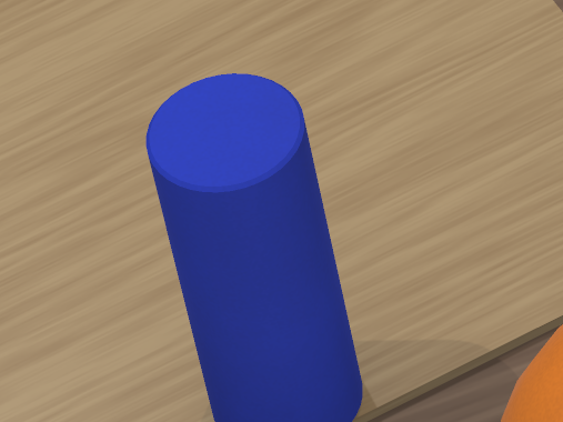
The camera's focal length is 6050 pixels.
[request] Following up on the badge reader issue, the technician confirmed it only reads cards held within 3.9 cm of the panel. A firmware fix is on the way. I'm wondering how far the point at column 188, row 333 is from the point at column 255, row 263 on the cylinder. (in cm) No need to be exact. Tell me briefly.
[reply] About 7 cm.
